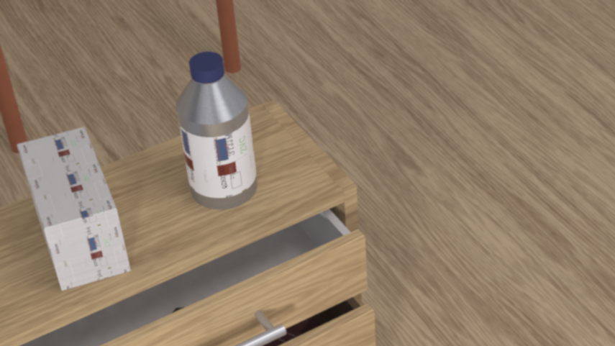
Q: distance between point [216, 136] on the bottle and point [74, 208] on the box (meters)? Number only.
0.142
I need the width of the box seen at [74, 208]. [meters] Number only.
0.064
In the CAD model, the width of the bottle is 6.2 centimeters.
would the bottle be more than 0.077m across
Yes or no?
no
